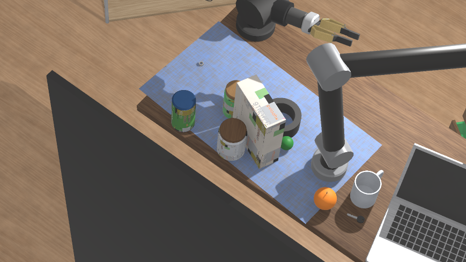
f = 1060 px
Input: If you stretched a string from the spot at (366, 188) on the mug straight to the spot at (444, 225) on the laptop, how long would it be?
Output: 0.23 m
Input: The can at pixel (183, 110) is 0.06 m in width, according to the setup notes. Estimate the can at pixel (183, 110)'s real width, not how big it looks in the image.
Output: 0.06 m
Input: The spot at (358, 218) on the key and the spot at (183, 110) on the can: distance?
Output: 0.52 m
